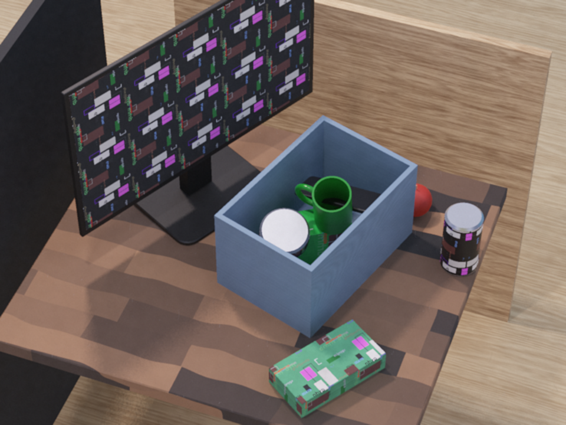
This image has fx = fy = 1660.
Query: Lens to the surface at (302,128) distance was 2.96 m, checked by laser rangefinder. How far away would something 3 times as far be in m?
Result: 8.88 m
